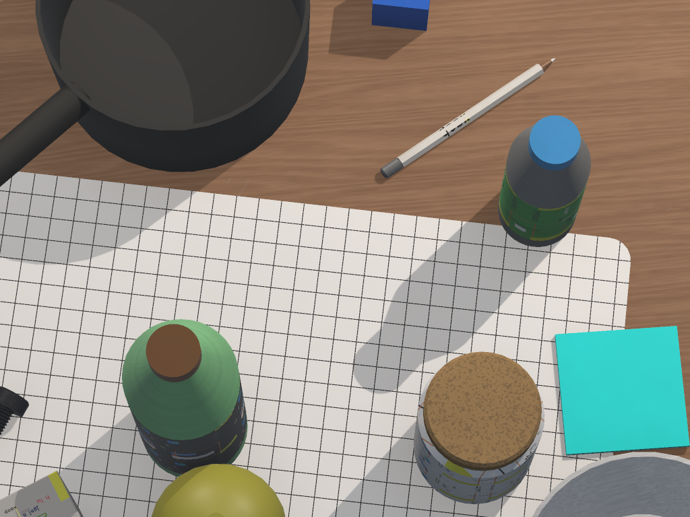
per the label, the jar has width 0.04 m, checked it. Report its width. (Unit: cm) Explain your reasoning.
Actual size ≈ 4.0 cm (as stated)
Answer: 4.0 cm
